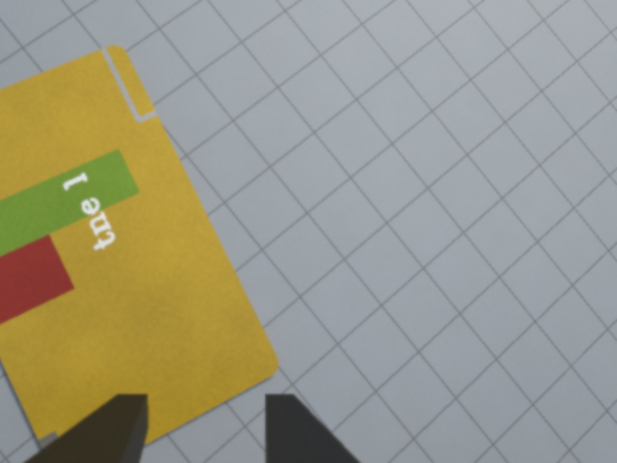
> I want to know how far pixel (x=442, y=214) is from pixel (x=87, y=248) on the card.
8.6 cm.
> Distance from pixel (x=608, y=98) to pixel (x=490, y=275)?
6.1 cm.
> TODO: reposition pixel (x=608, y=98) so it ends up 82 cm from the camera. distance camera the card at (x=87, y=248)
15.9 cm.
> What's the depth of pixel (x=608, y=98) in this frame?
19.7 cm.
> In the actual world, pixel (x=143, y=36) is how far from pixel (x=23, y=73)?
2.9 cm.
